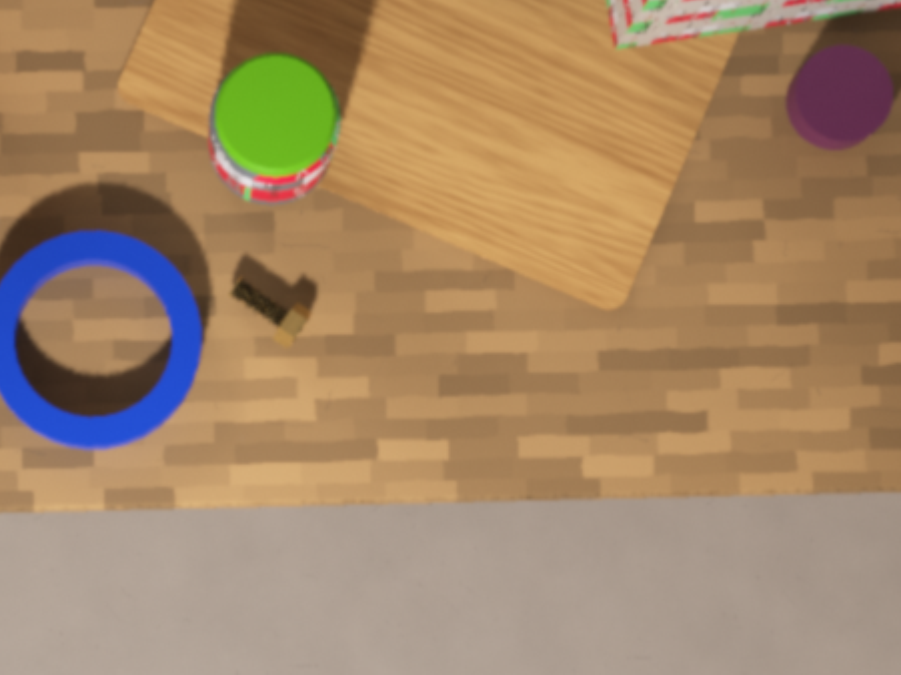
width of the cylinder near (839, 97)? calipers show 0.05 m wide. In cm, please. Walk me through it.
Real span = 5.0 cm (from the question)
Answer: 5.0 cm
